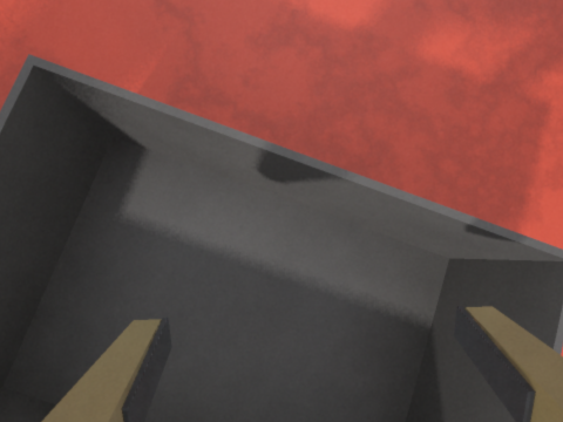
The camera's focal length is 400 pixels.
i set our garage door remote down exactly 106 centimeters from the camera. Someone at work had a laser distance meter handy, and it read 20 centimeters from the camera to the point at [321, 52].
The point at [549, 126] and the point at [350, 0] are 12 centimeters apart.
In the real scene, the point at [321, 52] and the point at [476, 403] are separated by 17 centimeters, point to point.
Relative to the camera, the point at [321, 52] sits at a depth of 20 centimeters.
